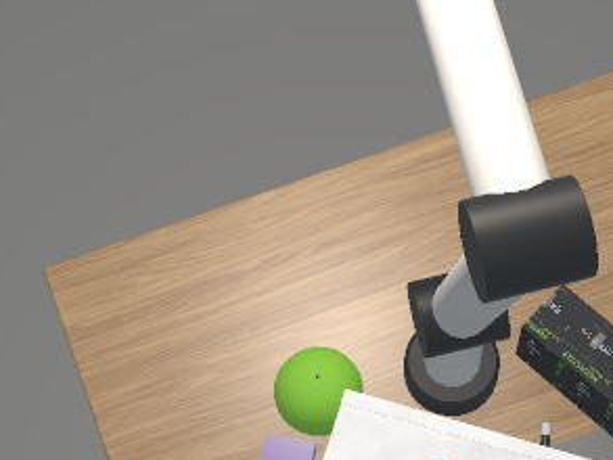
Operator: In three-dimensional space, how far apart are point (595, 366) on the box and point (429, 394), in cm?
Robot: 15.3 cm.
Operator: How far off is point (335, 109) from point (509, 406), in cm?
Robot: 104.1 cm.
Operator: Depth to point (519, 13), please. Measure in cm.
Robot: 267.8 cm.
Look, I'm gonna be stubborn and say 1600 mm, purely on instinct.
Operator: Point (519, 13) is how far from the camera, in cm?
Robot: 267.8 cm.
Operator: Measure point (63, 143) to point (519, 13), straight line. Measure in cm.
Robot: 70.1 cm.
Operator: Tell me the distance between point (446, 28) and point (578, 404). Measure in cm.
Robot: 56 cm.
